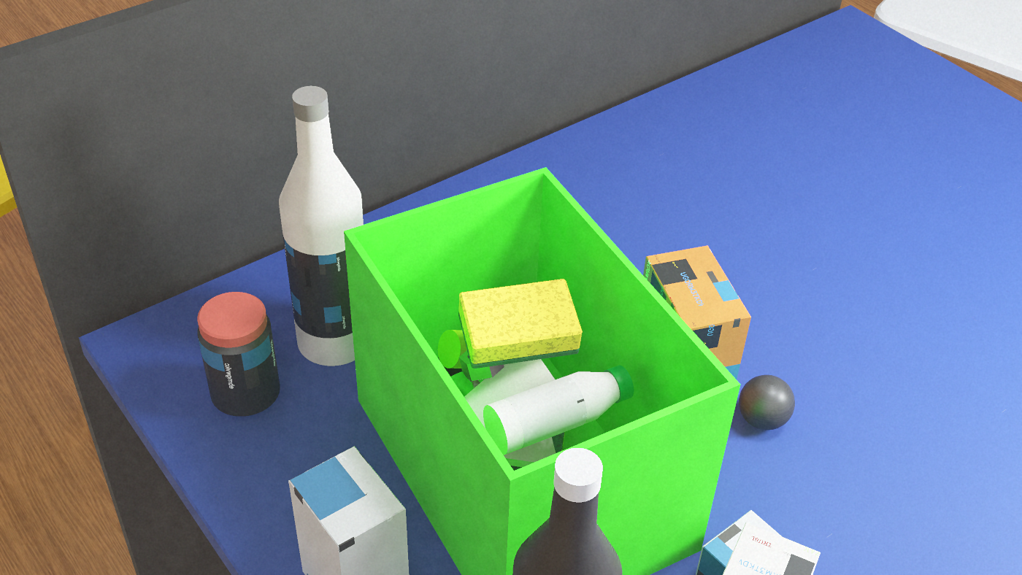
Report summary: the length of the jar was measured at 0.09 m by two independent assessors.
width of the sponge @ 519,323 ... 0.05 m
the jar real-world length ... 0.09 m
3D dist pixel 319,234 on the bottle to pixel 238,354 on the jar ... 0.1 m
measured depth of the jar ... 0.82 m
